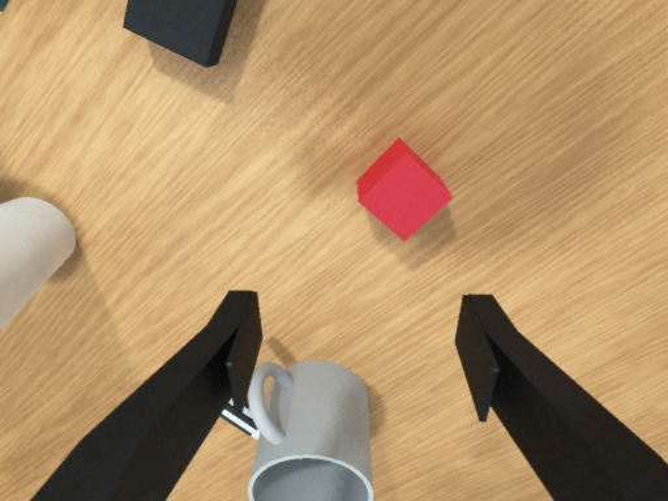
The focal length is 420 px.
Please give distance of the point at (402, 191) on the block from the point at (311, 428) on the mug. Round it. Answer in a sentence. As the crow flies, the point at (402, 191) on the block to the point at (311, 428) on the mug is 16 cm.
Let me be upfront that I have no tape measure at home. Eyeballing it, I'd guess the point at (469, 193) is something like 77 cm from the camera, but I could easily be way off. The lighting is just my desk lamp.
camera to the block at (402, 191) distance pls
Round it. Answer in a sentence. The scene depth at the block at (402, 191) is 22 cm.
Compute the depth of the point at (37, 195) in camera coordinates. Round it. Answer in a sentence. The depth of the point at (37, 195) is 27 cm.
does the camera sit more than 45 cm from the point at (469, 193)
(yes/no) no
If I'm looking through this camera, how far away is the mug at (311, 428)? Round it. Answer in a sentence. The z-distance from the camera to the mug at (311, 428) is 27 cm.
